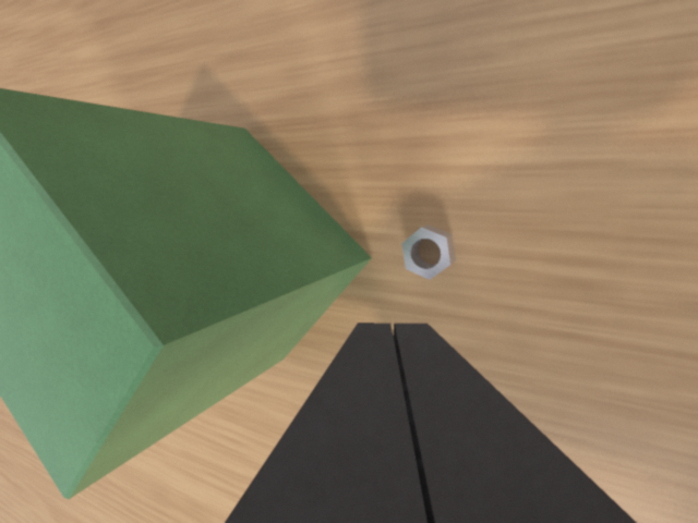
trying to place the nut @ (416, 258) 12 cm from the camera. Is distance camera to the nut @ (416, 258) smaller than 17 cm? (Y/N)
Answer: Y
